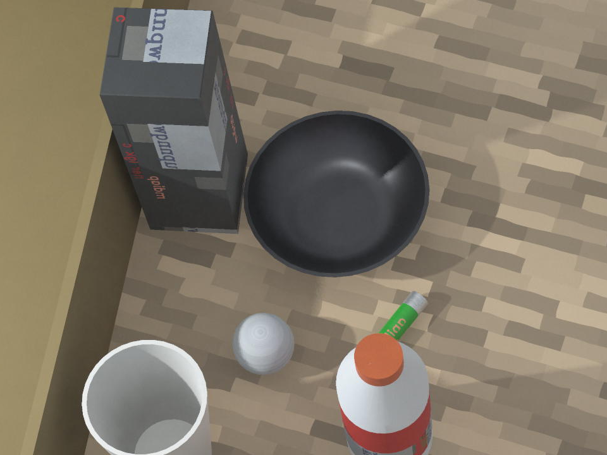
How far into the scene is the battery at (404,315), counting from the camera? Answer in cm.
129.1
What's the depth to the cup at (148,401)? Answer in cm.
125.6
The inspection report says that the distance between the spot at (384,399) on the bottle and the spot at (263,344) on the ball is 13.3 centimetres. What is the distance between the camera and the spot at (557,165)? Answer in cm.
130.8
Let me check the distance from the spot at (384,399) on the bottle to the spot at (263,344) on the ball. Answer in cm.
13.3
